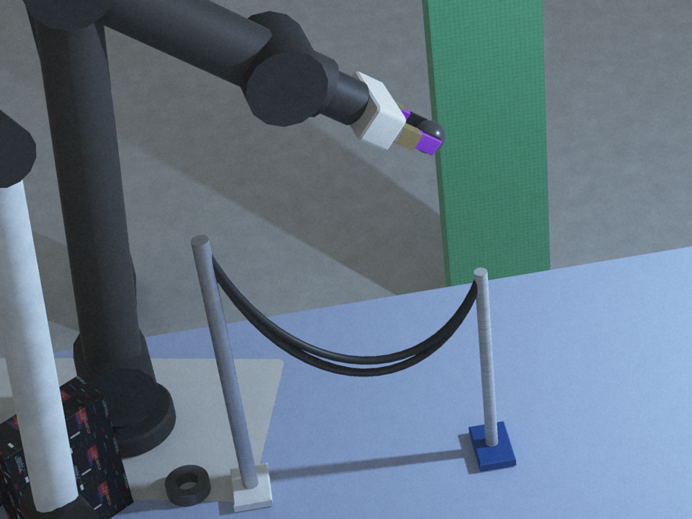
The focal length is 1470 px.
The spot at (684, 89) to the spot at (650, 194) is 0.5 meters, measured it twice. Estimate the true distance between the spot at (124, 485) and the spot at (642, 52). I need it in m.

approximately 2.7 meters

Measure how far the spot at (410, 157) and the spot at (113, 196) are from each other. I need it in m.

approximately 2.1 meters

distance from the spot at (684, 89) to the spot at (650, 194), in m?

0.5 meters

